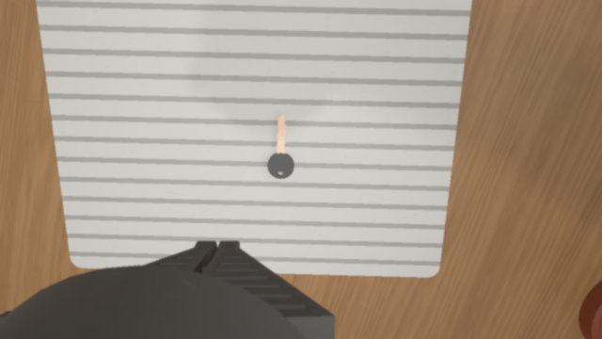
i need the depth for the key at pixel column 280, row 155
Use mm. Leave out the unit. 342
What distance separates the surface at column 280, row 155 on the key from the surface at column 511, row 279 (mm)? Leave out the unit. 236
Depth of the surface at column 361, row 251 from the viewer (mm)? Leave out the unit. 368
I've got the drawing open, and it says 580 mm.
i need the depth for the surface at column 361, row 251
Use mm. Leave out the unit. 580
